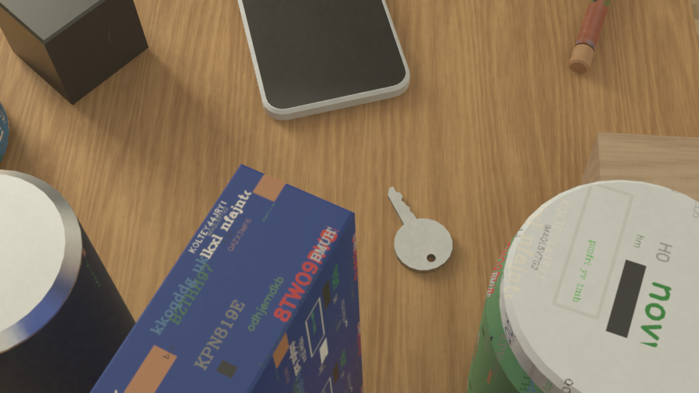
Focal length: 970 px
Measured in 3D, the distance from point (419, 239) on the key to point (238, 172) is 0.186 m.
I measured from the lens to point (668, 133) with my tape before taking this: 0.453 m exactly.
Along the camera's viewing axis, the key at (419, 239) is 0.425 m out.
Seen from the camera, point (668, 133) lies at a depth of 0.453 m.
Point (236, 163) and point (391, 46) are 0.096 m apart.
